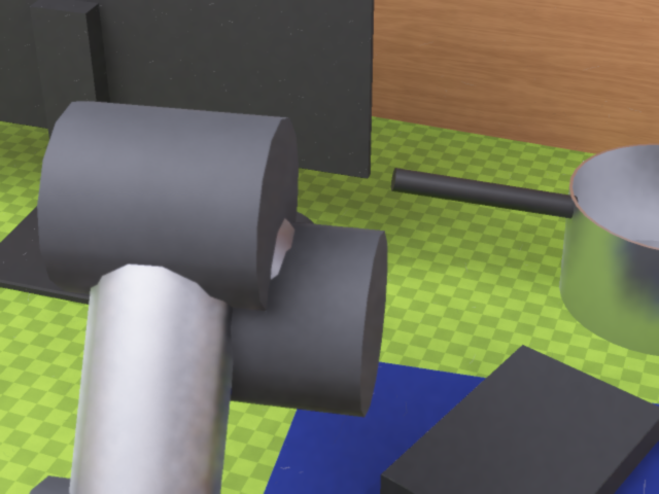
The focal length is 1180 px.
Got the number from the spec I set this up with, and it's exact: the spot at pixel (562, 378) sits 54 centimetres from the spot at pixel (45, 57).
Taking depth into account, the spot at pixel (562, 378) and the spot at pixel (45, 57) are 54 centimetres apart.
